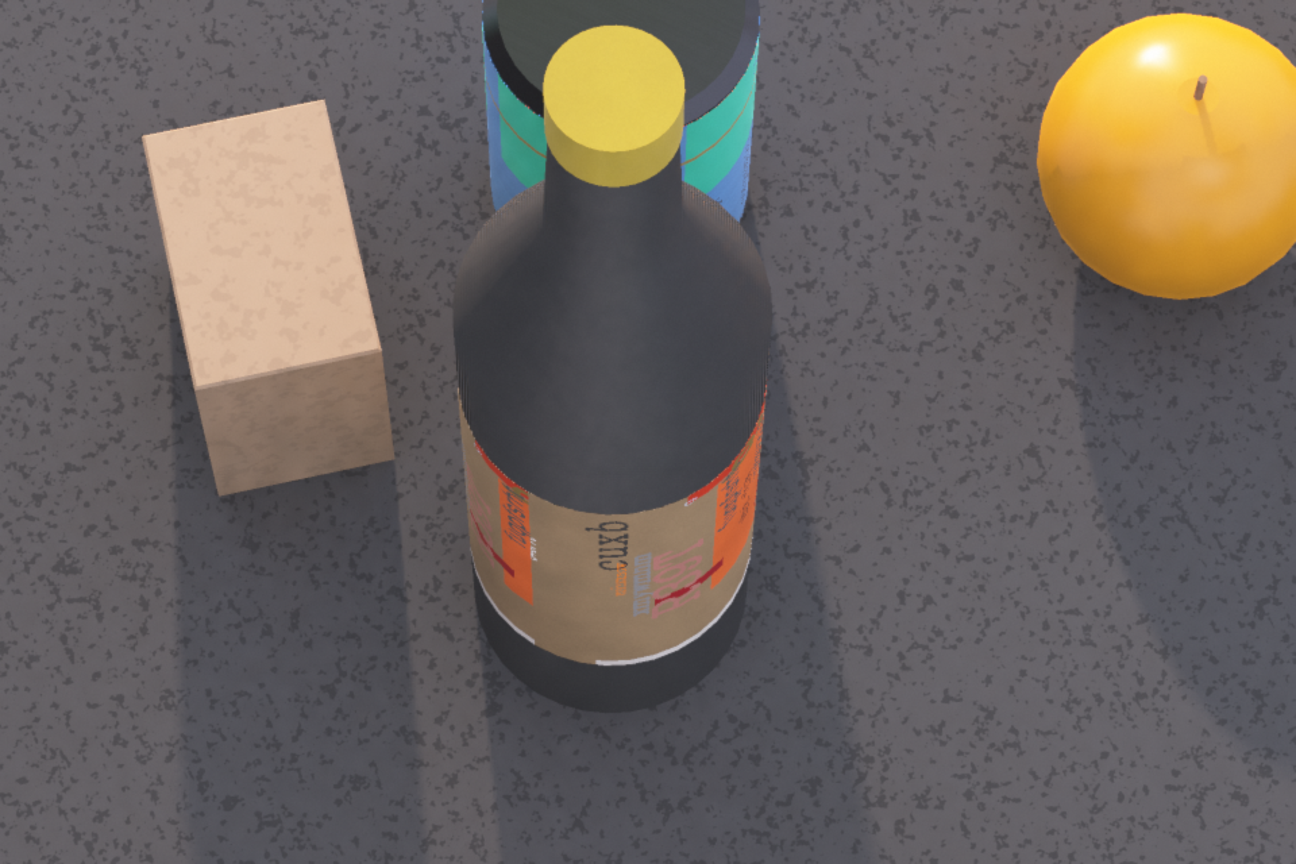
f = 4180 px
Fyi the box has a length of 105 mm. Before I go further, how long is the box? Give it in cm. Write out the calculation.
Physical size ≈ 10.5 cm (your figure)
There's nothing to calculate: the length is 10.5 cm.
